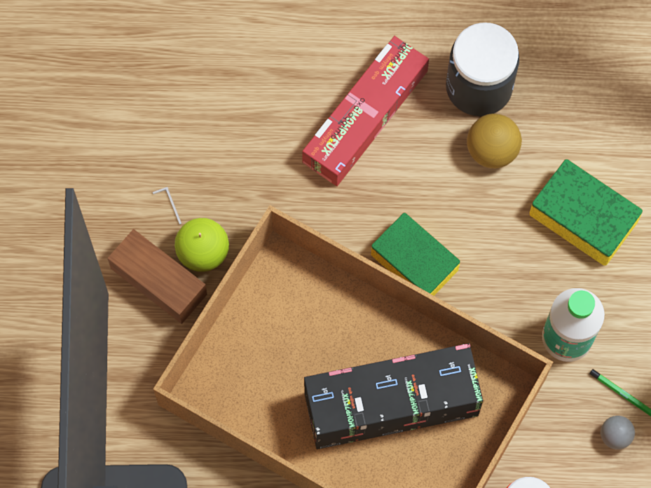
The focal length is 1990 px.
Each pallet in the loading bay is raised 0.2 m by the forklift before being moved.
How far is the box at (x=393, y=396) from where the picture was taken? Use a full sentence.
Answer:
In camera coordinates, the box at (x=393, y=396) has a depth of 2.28 m.
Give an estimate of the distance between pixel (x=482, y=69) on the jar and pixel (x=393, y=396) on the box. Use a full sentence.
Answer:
Taking depth into account, pixel (x=482, y=69) on the jar and pixel (x=393, y=396) on the box are 0.41 m apart.
